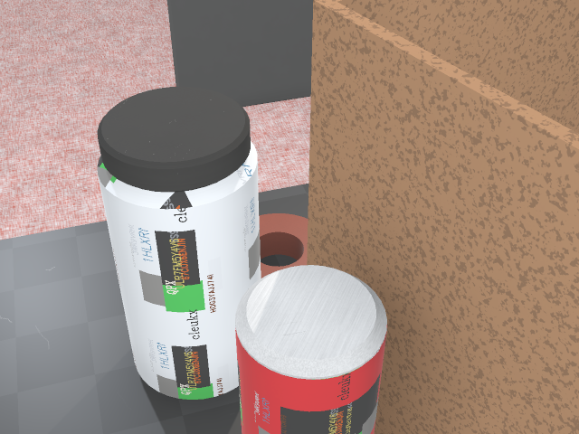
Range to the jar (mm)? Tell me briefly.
Maybe 312 mm.

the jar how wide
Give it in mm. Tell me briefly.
It's about 67 mm across.

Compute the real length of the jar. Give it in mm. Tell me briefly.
159 mm end to end.

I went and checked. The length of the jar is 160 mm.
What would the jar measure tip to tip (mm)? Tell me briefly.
It's 160 mm long.

